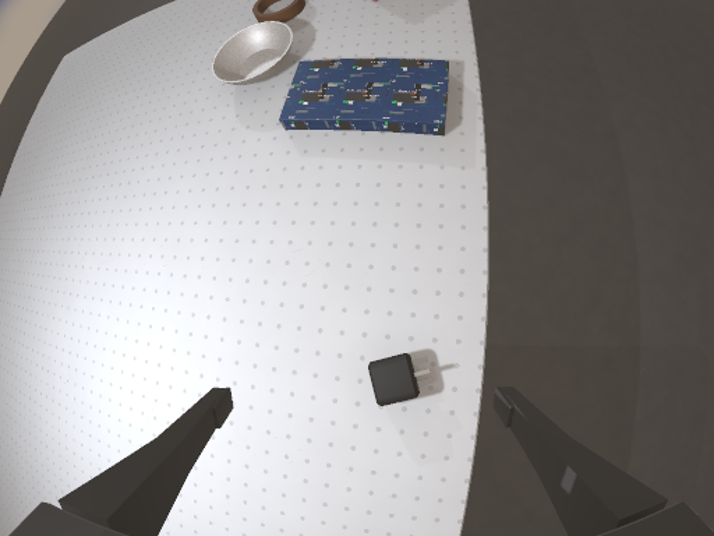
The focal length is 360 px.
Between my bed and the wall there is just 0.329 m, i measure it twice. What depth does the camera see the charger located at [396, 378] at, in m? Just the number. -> 0.327
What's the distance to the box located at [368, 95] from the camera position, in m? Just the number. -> 0.418
